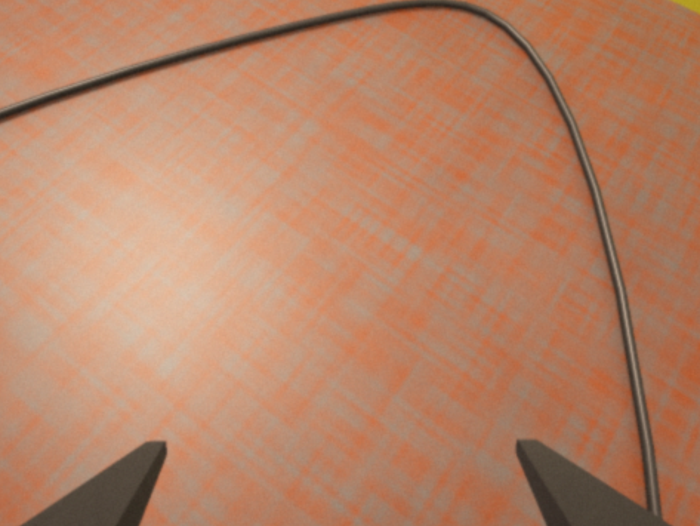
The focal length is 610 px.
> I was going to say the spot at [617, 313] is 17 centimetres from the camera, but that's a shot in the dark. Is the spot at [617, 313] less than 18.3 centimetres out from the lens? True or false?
false
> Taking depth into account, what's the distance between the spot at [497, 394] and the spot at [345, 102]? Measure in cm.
13.4 centimetres
